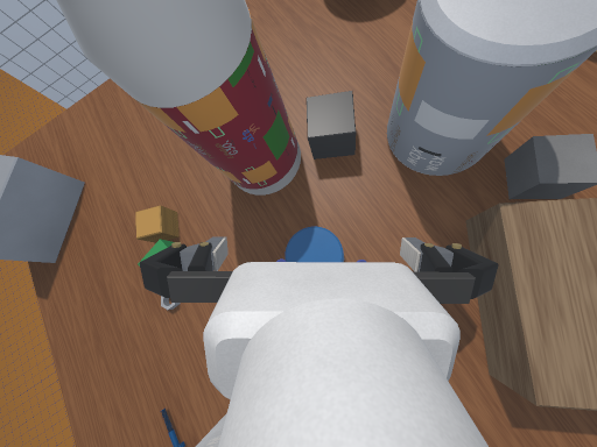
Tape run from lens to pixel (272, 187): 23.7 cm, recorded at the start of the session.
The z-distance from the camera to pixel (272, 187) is 23.7 cm.
